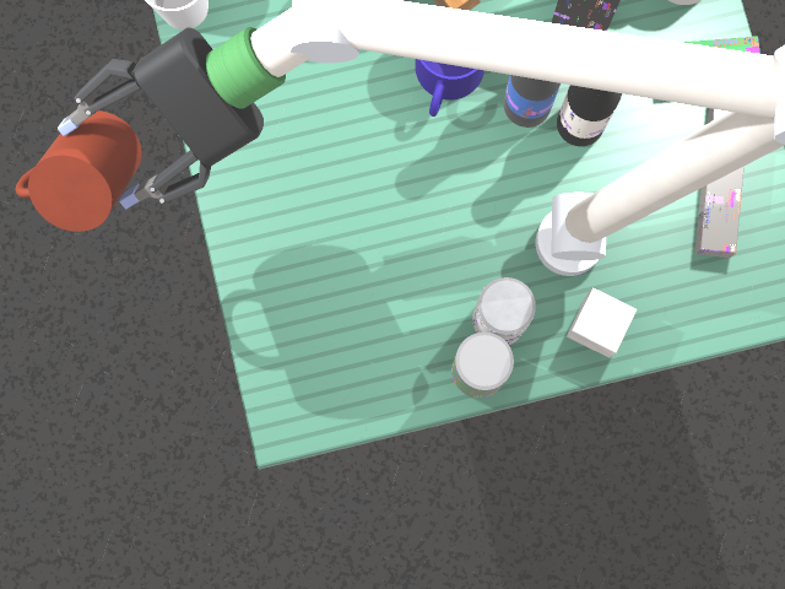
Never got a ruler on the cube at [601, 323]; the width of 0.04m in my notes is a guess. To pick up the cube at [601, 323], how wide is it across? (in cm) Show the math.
Depth ≈ 166.8 cm
Opposite edges: (579, 312), (624, 334)
Apparent size = √((624 − 579)² + (334 − 312)²) = 50 px
Focal length ≈ 1410 px
Physical size = depth × apparent size ÷ focal length = 166.8 × 50 ÷ 1410 = 5.9 cm
